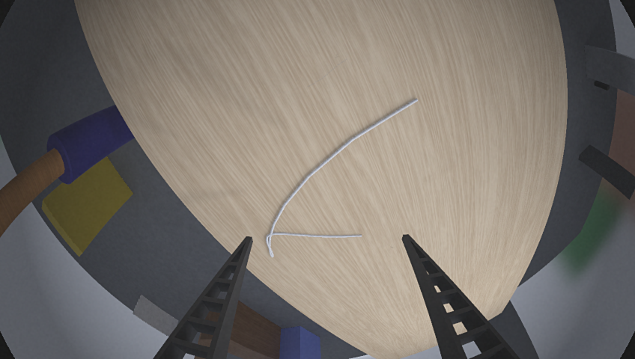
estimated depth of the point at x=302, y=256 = 28.5 cm
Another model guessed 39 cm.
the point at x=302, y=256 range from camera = 28.5 cm
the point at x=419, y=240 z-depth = 28.2 cm
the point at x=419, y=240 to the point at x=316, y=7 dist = 30.8 cm
